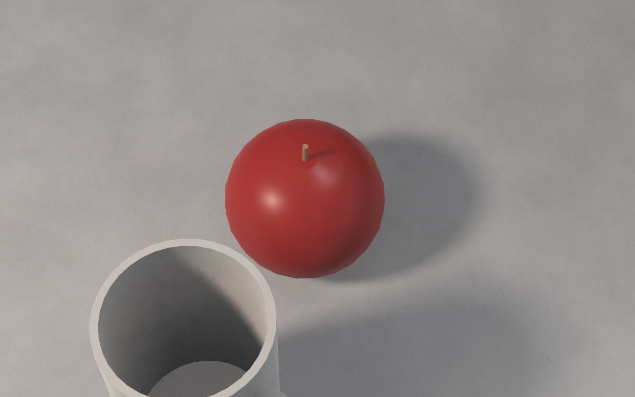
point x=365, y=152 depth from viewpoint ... 19.5 in
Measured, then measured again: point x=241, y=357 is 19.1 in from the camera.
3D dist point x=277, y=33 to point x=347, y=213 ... 6.3 in
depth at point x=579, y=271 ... 20.9 in
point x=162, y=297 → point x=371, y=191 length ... 4.3 in
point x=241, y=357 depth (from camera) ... 19.1 in
